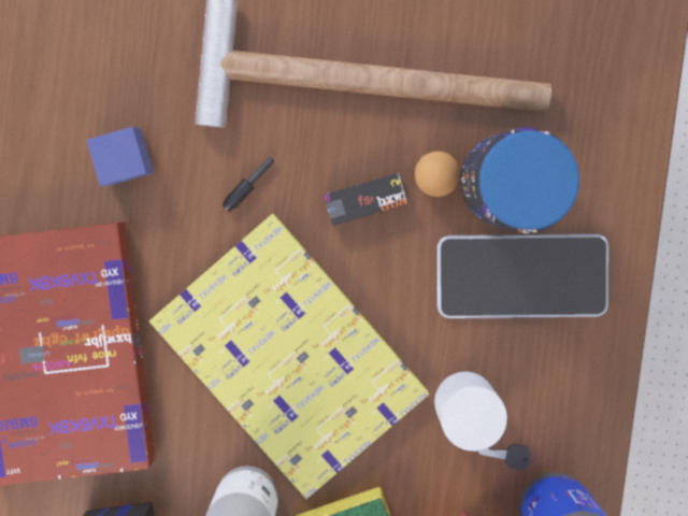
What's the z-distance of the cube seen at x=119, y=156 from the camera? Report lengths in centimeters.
Along the camera's viewing axis, the cube seen at x=119, y=156 is 94.7cm out.
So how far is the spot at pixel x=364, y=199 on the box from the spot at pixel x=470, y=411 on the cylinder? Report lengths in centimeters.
From the spot at pixel x=364, y=199 on the box to the spot at pixel x=470, y=411 on the cylinder it is 20.5cm.
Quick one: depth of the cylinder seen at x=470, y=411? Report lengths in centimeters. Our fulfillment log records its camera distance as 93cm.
The cylinder seen at x=470, y=411 is at a depth of 93cm.
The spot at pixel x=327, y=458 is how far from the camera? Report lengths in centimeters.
Measured from the camera, the spot at pixel x=327, y=458 is 98.8cm away.
